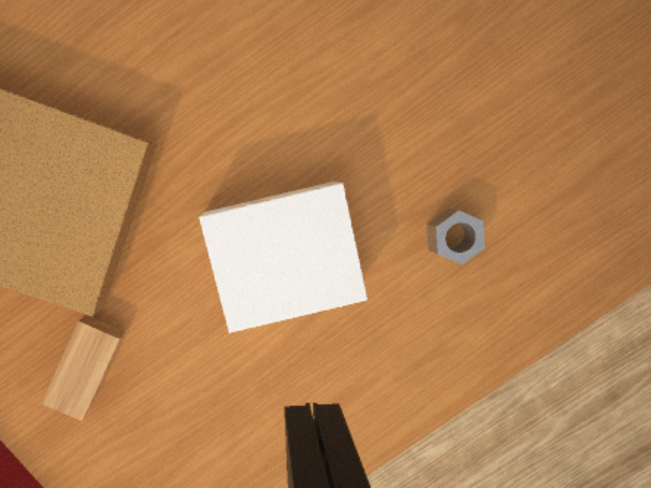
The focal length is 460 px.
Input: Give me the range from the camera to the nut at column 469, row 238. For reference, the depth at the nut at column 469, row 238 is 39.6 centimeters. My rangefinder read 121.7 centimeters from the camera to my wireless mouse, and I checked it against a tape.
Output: 39.6 centimeters
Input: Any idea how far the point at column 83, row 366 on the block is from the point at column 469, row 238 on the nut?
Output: 33.5 centimeters
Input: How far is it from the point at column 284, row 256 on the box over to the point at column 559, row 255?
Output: 24.3 centimeters
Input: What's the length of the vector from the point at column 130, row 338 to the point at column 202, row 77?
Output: 22.6 centimeters
